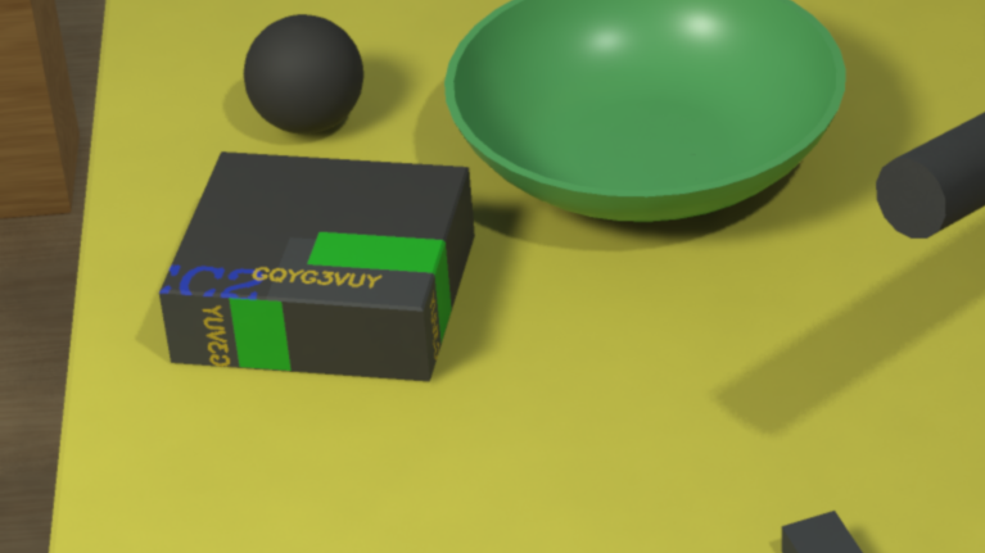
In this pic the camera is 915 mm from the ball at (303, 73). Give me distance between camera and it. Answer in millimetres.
915 mm
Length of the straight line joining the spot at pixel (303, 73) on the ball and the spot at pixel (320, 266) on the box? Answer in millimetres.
99 mm
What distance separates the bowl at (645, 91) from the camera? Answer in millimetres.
949 mm
